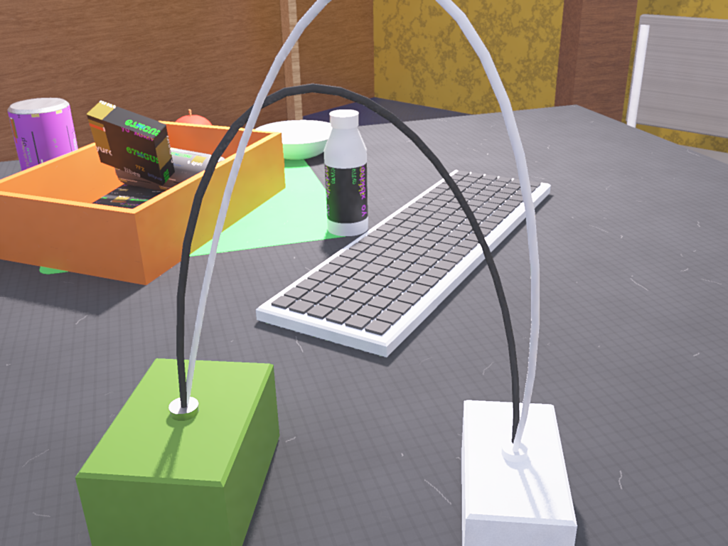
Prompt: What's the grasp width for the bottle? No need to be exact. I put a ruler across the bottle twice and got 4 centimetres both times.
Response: 4 centimetres

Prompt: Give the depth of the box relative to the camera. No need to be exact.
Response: 72 centimetres

